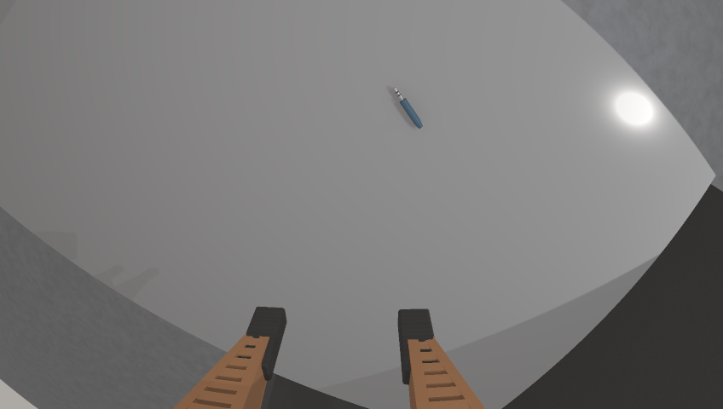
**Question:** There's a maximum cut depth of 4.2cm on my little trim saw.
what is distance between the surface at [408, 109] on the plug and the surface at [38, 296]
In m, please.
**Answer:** 2.604

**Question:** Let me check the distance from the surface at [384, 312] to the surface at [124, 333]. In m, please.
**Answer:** 1.983

